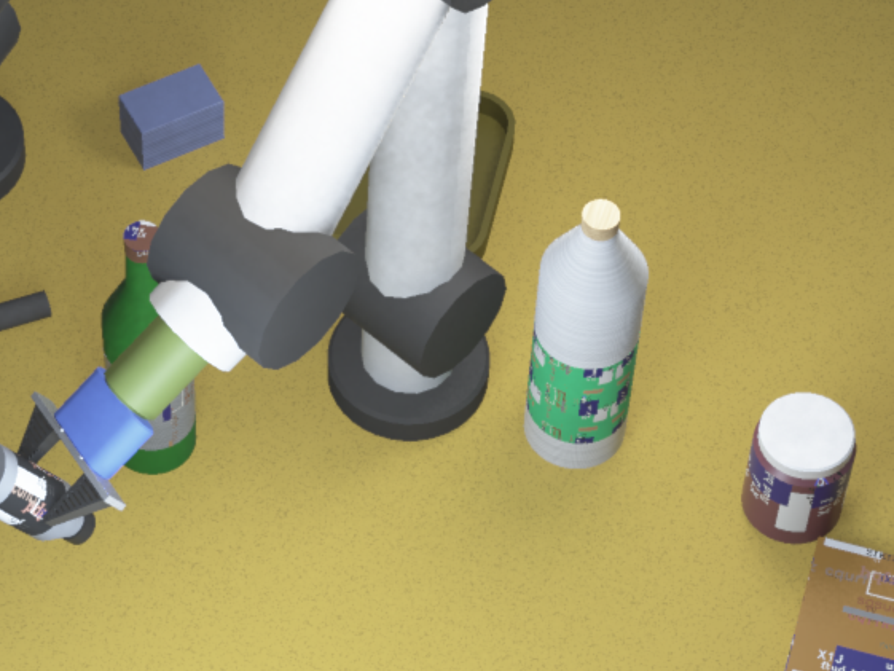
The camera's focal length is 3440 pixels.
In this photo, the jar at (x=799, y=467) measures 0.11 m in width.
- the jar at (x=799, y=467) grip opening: 0.11 m.
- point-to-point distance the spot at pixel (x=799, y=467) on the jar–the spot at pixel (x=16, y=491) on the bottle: 0.91 m.
